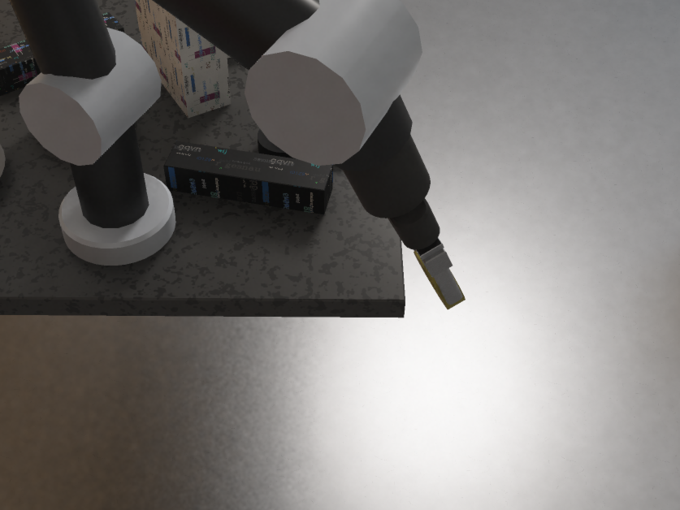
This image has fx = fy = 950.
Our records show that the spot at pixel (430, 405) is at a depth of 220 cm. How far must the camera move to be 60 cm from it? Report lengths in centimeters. 160
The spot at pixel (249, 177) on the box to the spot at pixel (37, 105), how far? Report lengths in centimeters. 31.4
